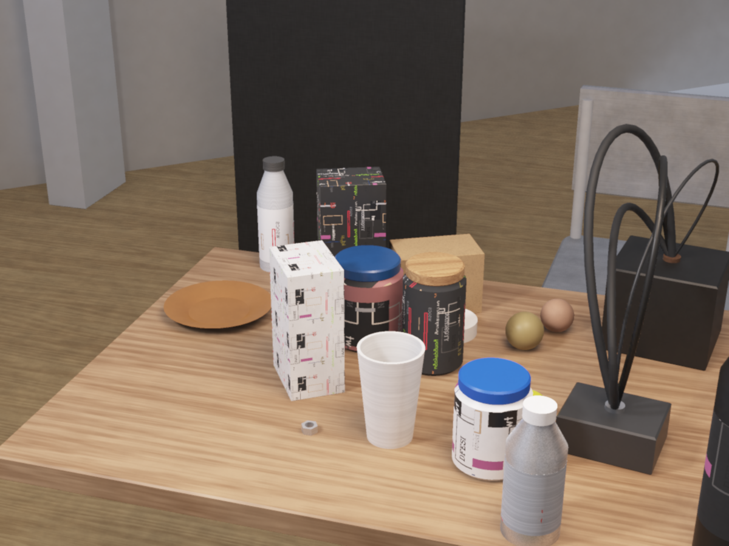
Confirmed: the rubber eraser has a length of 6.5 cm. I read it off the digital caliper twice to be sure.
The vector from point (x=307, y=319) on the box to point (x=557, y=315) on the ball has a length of 34.7 cm.
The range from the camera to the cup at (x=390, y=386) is 109.9 cm.
